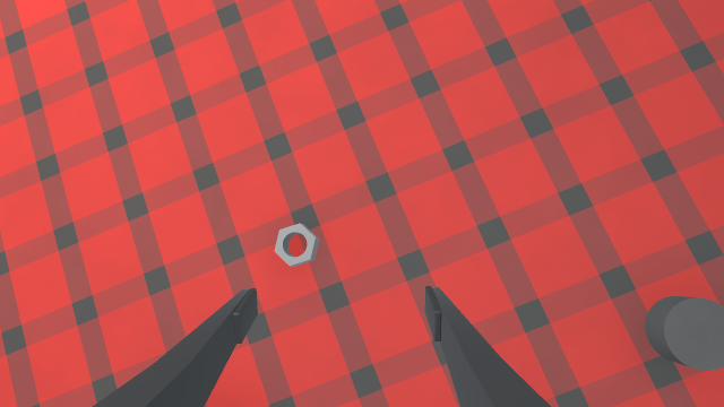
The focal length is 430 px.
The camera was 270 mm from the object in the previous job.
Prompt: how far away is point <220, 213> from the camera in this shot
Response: about 315 mm

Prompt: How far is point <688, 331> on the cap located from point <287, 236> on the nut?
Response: about 249 mm

